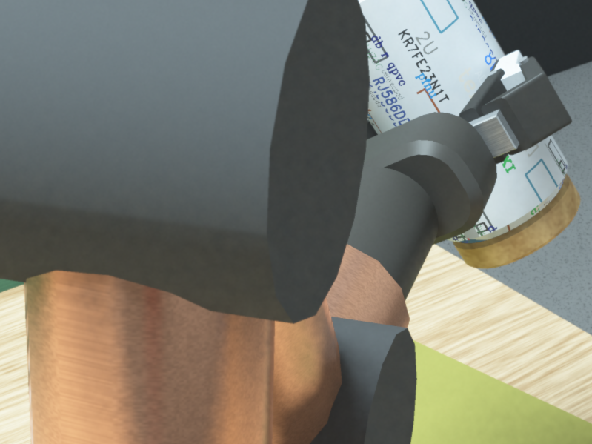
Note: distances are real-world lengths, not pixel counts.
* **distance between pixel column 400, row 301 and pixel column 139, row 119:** 24 centimetres
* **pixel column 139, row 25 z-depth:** 29 centimetres
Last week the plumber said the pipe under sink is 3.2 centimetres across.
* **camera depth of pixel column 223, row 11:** 29 centimetres
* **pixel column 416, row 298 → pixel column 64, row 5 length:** 70 centimetres
